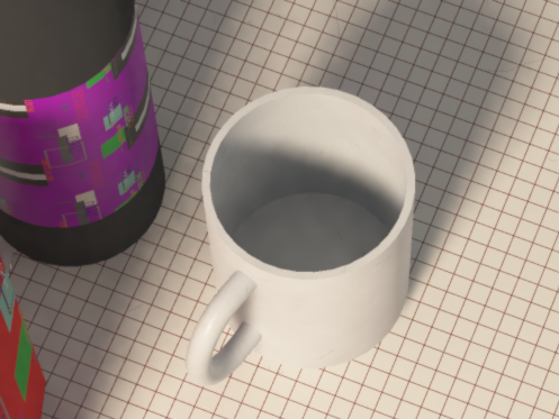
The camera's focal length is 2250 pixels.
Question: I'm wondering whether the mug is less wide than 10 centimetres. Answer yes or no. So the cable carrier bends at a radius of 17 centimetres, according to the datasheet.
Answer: Yes.

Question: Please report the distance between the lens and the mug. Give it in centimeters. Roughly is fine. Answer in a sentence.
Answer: That's 93 centimetres.

